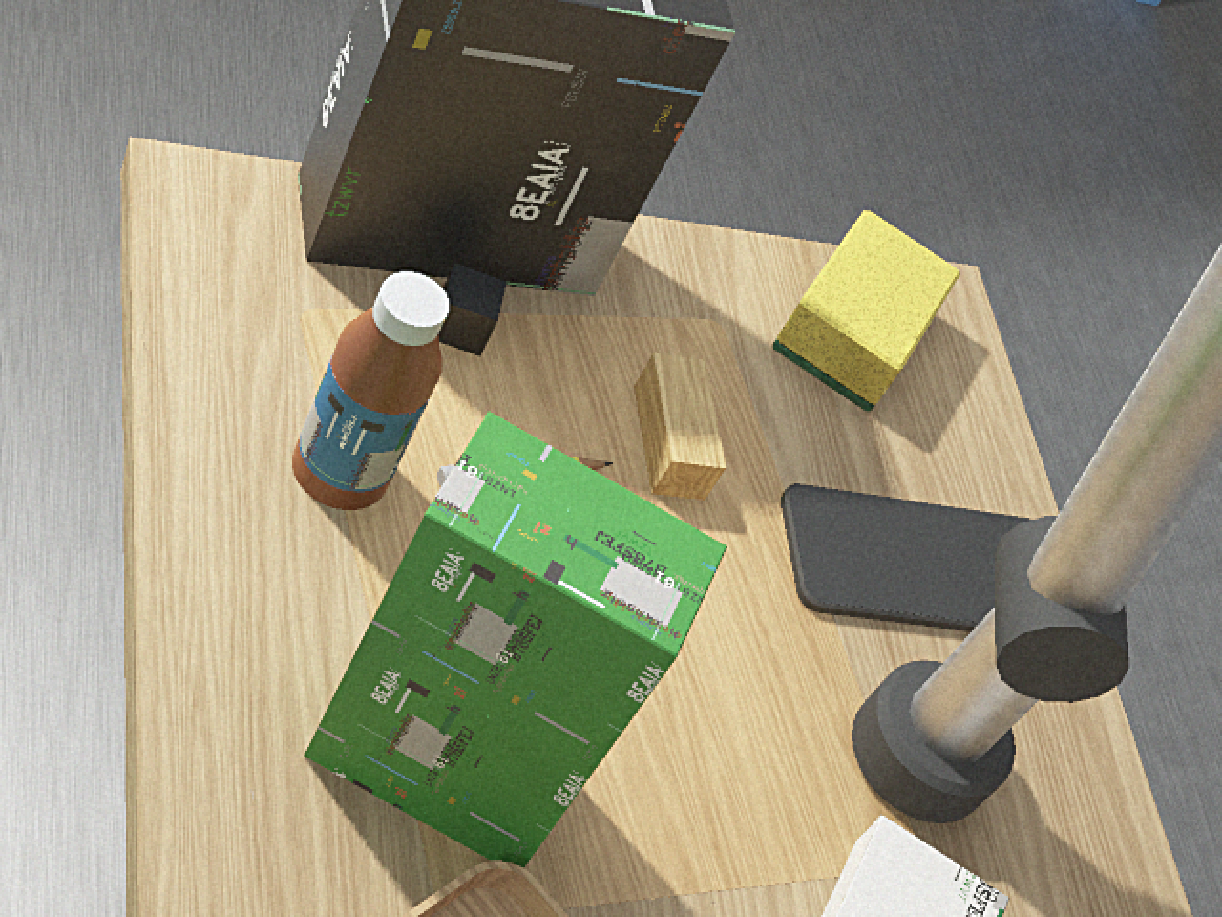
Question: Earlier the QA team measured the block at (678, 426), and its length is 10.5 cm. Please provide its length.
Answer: 10.5 cm

